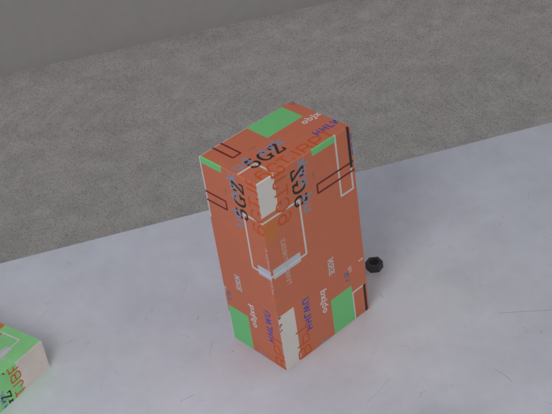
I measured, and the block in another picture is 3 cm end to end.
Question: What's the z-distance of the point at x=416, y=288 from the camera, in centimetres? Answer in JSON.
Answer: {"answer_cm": 95.3}

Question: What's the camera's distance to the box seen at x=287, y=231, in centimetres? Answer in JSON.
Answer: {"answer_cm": 83.4}

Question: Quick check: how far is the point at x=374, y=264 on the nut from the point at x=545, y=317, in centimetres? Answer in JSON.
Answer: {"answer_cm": 15.2}

